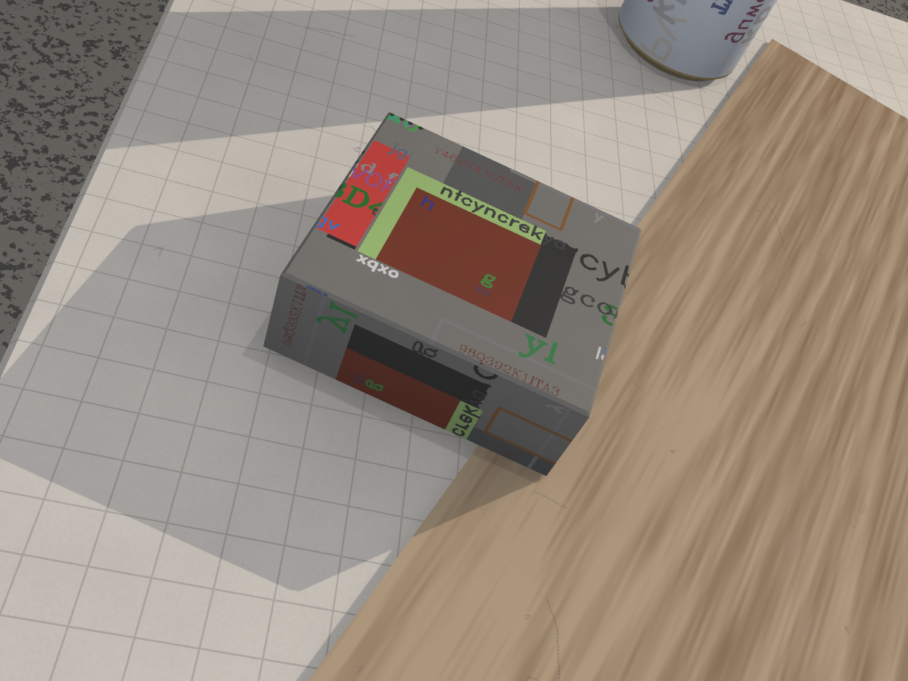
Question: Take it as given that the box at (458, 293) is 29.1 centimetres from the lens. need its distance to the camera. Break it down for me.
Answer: Distance = 29.1 cm, as given
Answer: 29.1 cm
